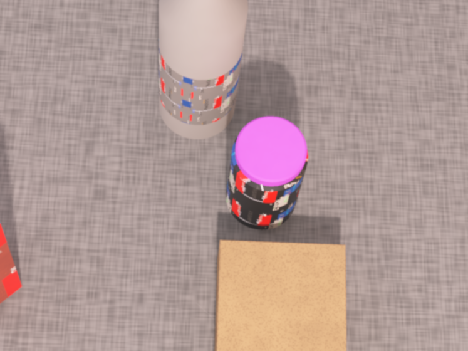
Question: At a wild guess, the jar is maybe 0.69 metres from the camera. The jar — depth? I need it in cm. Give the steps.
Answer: Physical size ≈ 7.6 cm
Edge pixels: (230, 164), (302, 181)
Apparent size = √((302 − 230)² + (181 − 164)²) = 74 px
Focal length ≈ 1270 px
Depth = focal length × physical size ÷ apparent size = 1270 × 7.6 ÷ 74 = 130.4 cm
